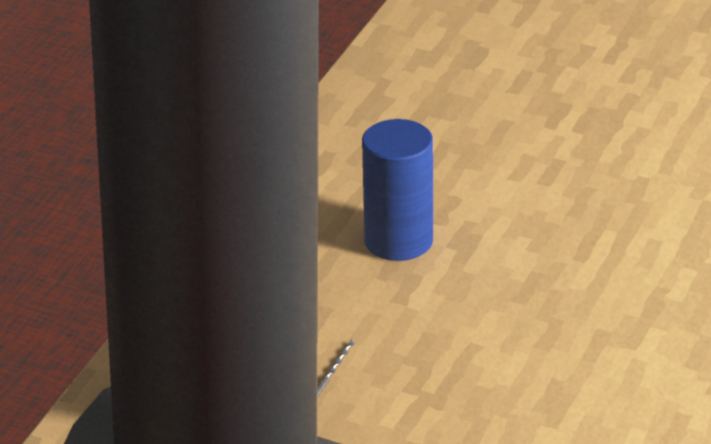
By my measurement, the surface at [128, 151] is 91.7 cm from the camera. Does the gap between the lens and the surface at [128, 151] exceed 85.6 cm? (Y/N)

Y

